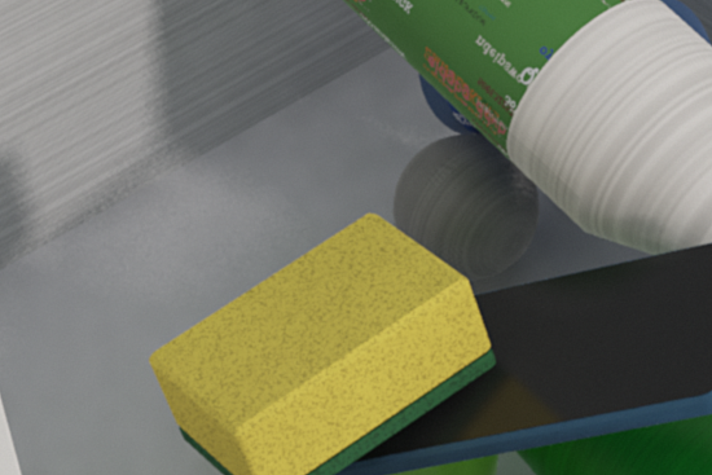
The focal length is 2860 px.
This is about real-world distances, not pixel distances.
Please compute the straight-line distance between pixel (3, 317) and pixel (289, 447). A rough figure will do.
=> approx. 26 cm
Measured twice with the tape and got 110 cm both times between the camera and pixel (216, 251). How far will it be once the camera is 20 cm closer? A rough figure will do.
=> 90 cm
